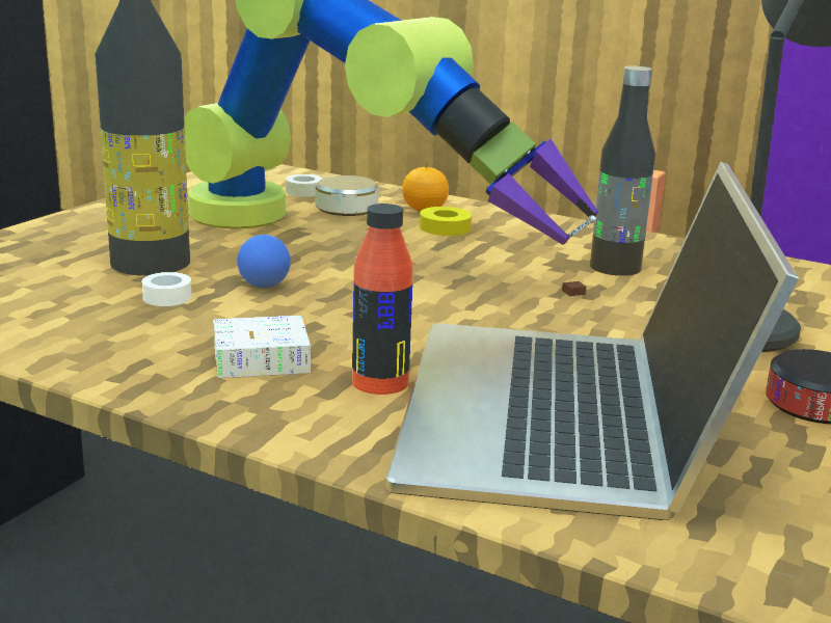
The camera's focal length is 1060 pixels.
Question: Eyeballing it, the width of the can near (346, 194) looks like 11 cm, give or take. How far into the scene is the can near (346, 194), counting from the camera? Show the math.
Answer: True span ≈ 8.2 cm
Edges: (316, 195), (378, 195)
Span in pixels = 378 − 316 = 62 px
Distance from the camera = focal length × true span / span in pixels = 1060 × 8.2 / 62 = 140.2 cm
